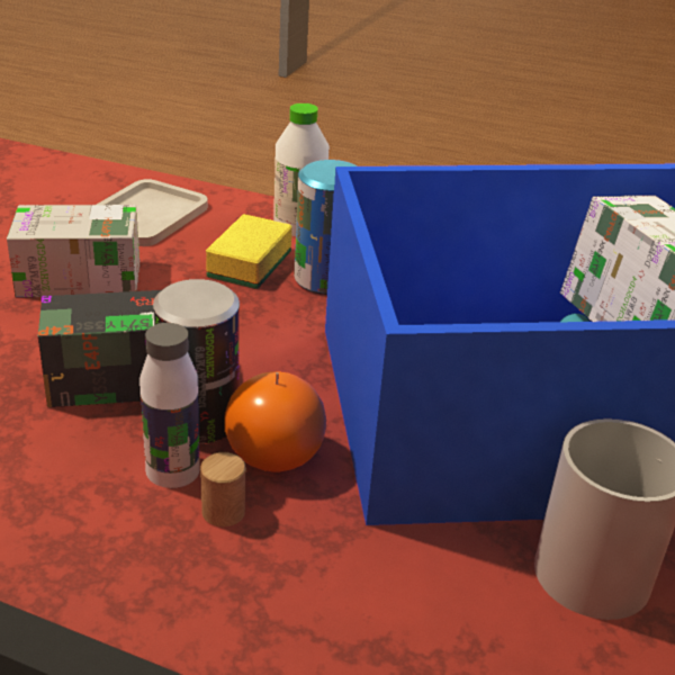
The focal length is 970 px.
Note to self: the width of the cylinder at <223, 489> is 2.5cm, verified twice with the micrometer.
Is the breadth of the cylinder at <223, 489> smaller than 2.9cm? Yes
